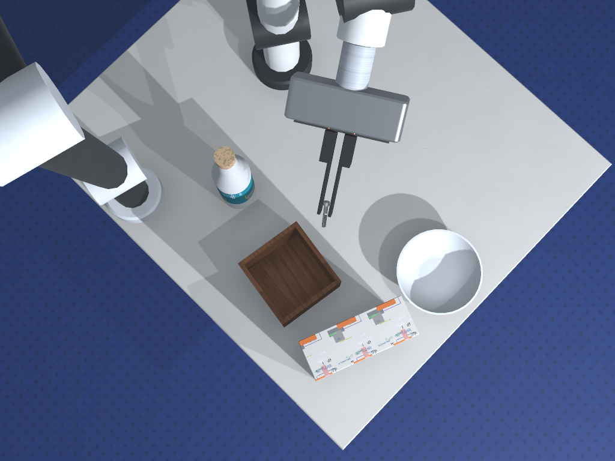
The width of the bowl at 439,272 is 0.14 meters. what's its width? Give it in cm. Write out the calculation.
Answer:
Physical size = 14.0 cm (your figure)
So the width is 14.0 cm.
